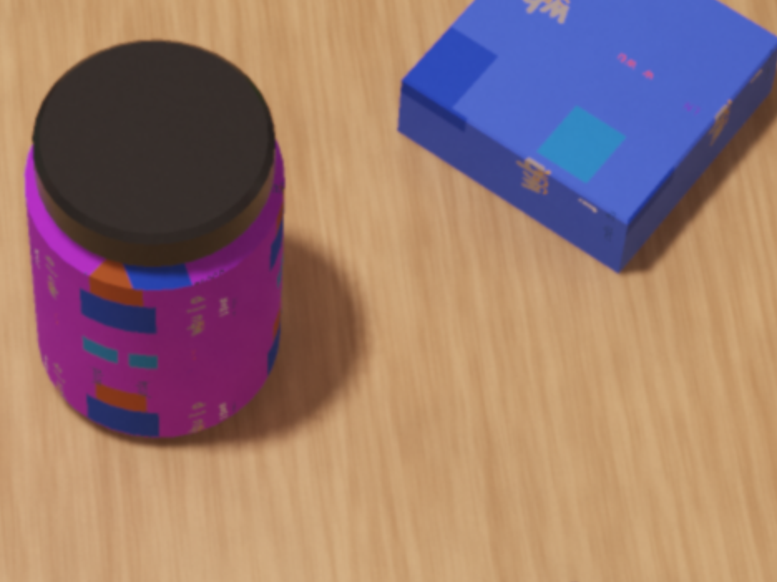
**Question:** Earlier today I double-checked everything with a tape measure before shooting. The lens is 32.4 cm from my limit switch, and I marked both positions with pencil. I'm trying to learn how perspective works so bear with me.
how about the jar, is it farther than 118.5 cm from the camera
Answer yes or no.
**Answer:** no

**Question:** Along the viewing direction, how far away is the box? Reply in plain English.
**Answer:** The distance between the lens and the box is 97.4 cm.

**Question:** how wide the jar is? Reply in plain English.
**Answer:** Measured across, the jar comes to 6.5 cm.

